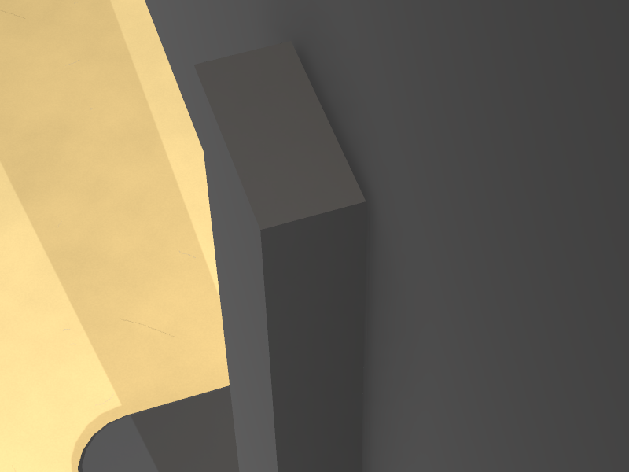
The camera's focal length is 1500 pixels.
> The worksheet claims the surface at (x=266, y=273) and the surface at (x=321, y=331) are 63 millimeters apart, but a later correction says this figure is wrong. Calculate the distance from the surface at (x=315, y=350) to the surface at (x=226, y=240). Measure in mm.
~40mm
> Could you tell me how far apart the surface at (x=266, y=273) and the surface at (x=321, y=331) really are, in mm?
~32mm
